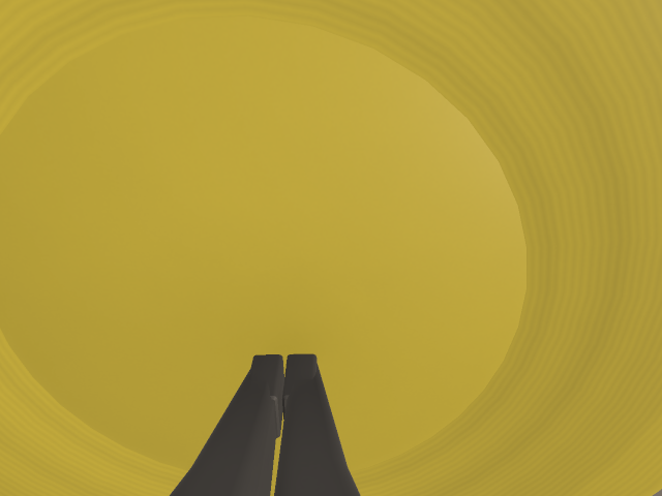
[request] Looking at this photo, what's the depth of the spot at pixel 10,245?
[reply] approximately 3.6 inches
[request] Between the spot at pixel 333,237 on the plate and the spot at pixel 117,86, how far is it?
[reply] approximately 2.1 inches
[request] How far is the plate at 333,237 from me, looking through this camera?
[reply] approximately 3.6 inches
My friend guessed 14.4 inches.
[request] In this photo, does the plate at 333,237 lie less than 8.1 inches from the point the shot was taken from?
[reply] yes
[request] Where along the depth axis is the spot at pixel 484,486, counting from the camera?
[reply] approximately 4.9 inches
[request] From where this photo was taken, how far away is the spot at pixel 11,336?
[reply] approximately 4.1 inches
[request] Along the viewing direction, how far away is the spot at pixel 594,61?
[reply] approximately 2.7 inches
